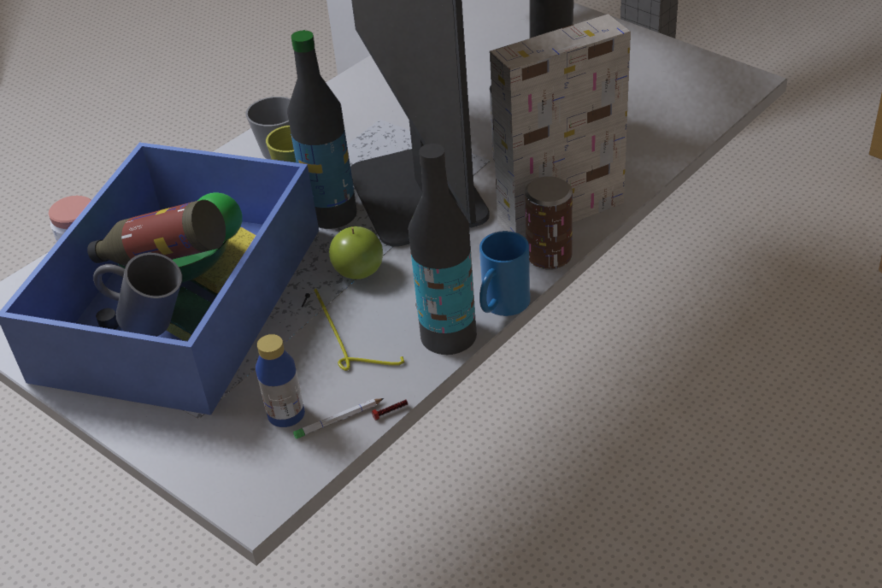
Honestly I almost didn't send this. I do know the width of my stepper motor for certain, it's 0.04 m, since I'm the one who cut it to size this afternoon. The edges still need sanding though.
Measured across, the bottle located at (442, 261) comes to 0.07 m.
